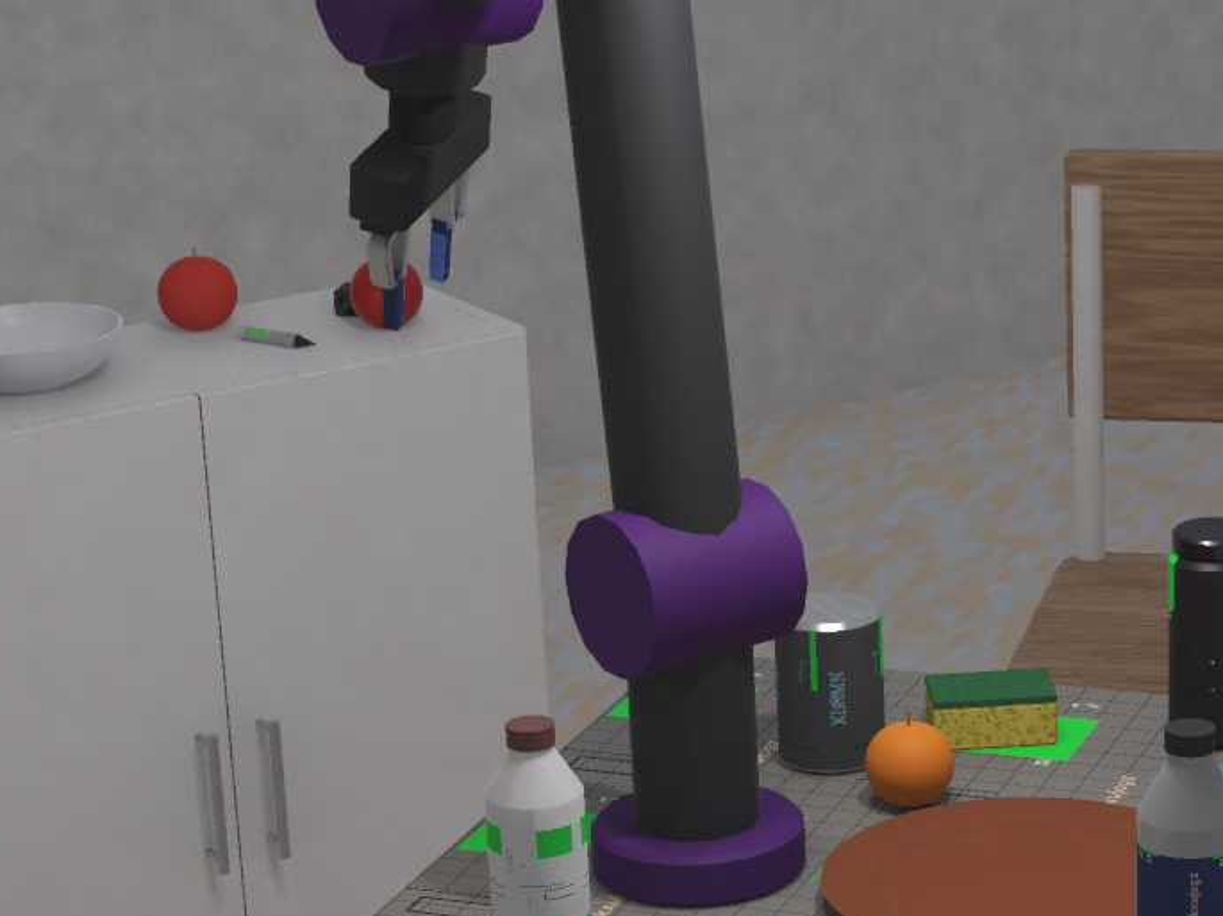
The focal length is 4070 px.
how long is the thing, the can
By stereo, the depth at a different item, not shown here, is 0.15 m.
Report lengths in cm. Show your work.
Depth ≈ 277.7 cm
Endpoints: (827, 593), (832, 773)
Size in the image = √((832 − 827)² + (773 − 593)²) = 180 px
Physical size = depth × size in the image / focal length = 277.7 × 180 / 4070 = 12.3 cm
